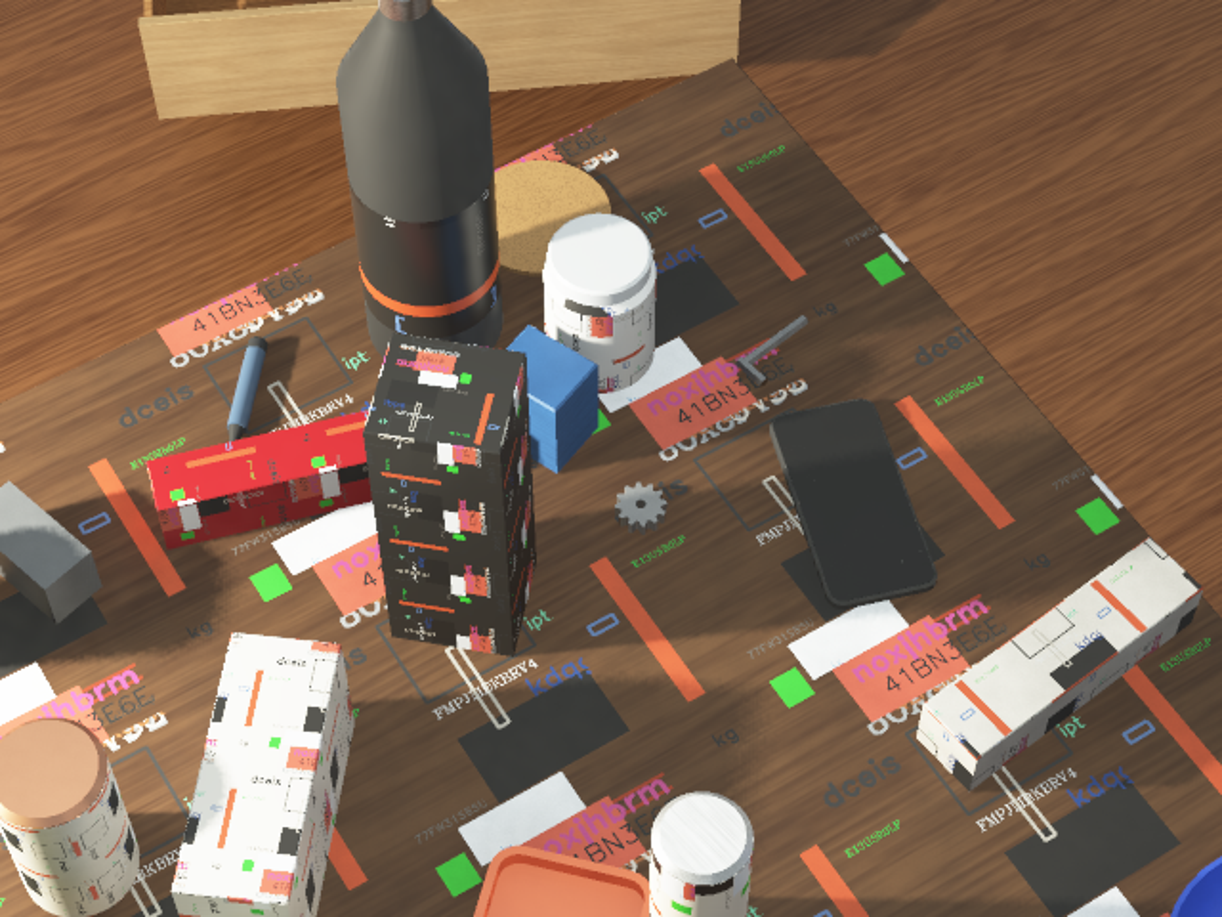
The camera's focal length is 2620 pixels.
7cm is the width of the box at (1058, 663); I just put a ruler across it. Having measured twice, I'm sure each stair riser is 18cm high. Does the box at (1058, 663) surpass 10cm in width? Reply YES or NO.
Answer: NO
